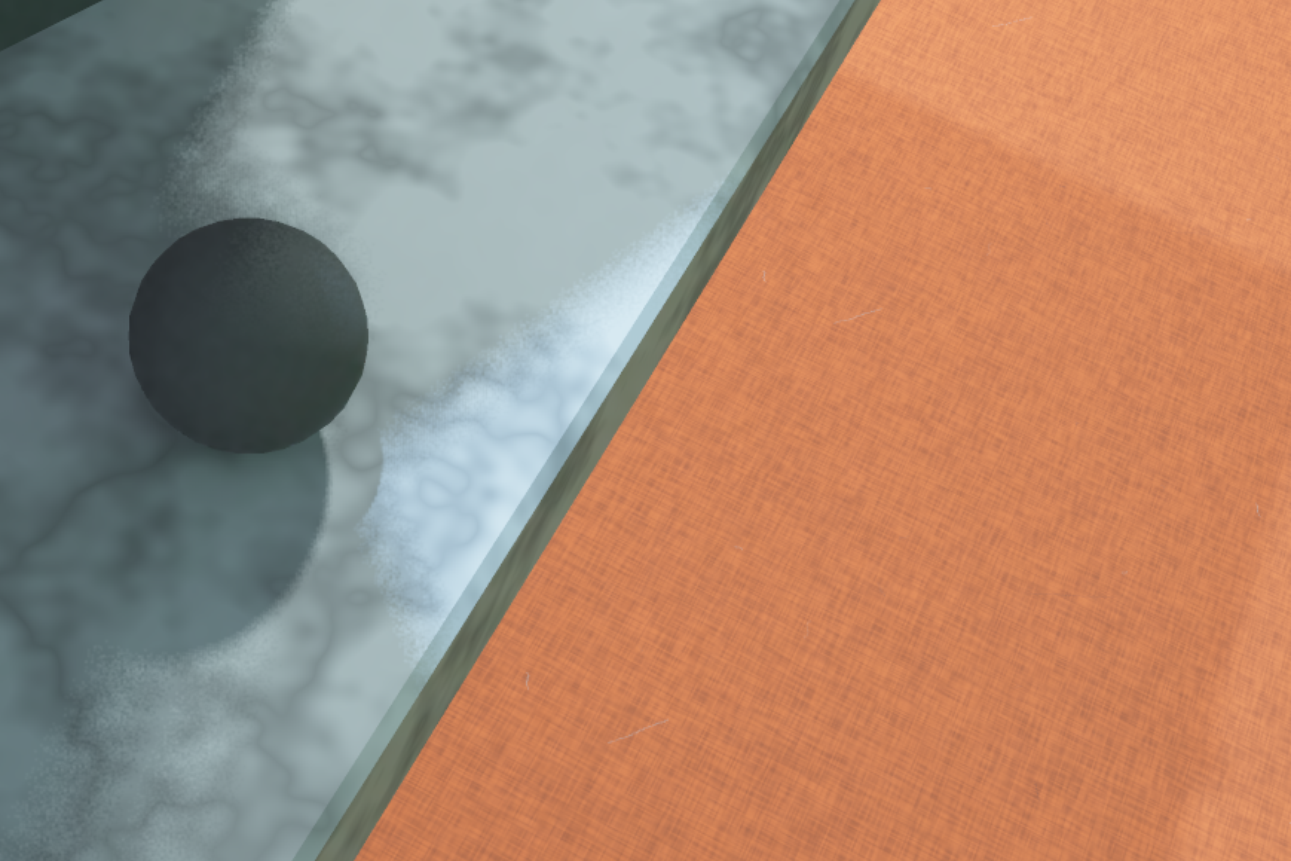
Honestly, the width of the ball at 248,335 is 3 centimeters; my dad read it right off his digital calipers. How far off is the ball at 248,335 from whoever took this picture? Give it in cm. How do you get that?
Physical size = 3.0 cm (given)
Endpoints: (129, 335), (367, 335)
Size in the image = 367 - 129 = 238 px
Focal length ≈ 1900 px
Distance = focal length × physical size / size in the image = 1900 × 3.0 / 238 = 23.9 cm
